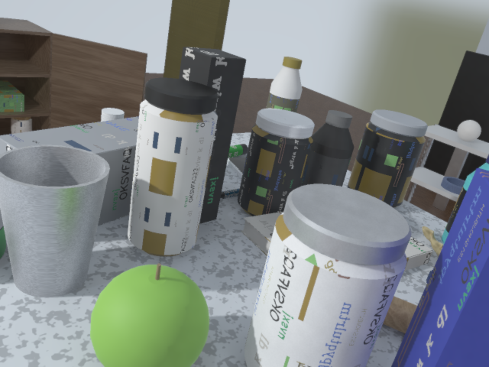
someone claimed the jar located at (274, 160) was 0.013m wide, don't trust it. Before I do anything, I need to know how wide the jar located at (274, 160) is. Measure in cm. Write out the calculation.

Distance ≈ 49.0 cm
Edge pixels: (246, 158), (304, 170)
Apparent span = sqrt((304 - 246)^2 + (170 - 158)^2) = 59 px
Focal length ≈ 440 px
True span = distance * apparent span / focal length = 49.0 * 59 / 440 = 6.6 cm
